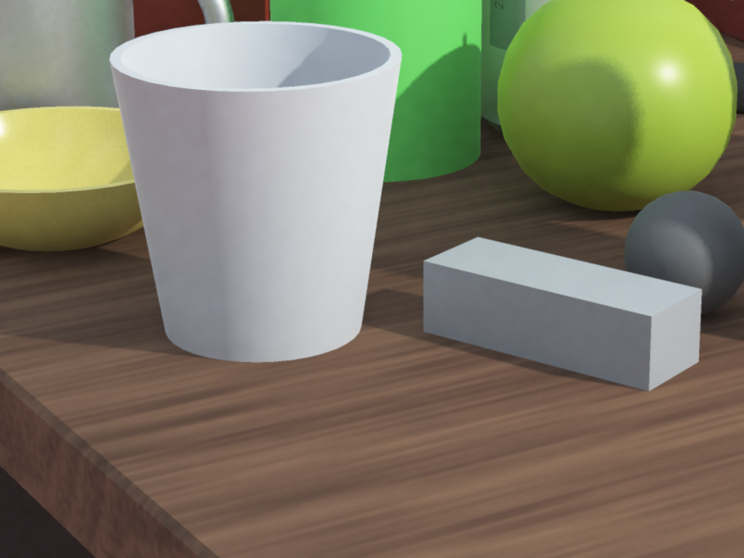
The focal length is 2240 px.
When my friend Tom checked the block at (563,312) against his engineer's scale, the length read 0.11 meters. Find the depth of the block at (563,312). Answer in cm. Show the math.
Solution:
Real span ~ 11.0 cm (as stated)
Endpoints: (424, 281), (698, 345)
Apparent span = sqrt((698 - 424)**2 + (345 - 281)**2) = 281 px
Depth = focal length * real span / apparent span = 2240 * 11.0 / 281 = 87.7 cm
